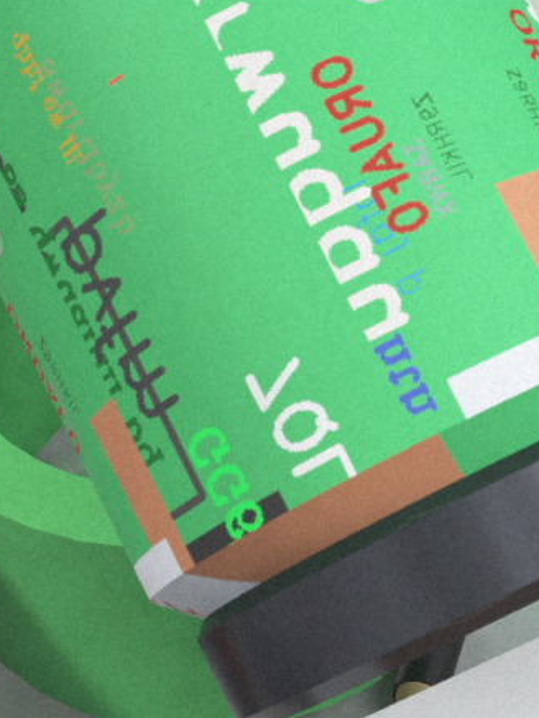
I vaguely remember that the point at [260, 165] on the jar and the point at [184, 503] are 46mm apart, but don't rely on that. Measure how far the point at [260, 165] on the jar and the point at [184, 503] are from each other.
38mm
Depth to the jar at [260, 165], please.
182mm
